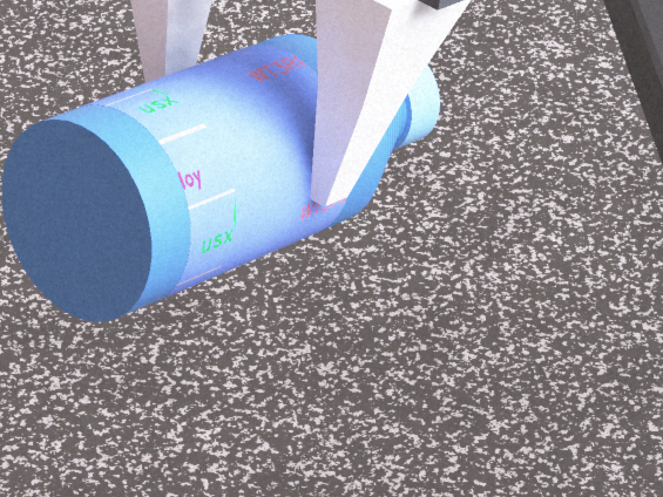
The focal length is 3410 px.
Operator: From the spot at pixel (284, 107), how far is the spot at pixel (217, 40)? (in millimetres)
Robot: 1923 millimetres.
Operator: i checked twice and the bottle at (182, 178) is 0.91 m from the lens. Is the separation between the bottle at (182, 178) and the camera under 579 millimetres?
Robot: No.
